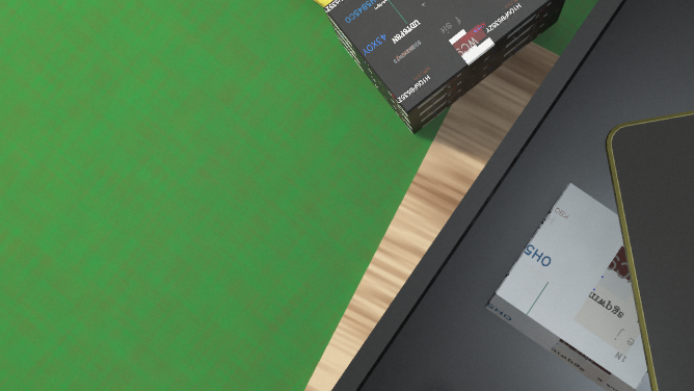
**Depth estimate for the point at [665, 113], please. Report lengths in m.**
1.38 meters

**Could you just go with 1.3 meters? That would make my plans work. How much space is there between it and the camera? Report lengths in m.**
1.38 meters

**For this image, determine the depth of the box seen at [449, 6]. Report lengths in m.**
1.21 meters

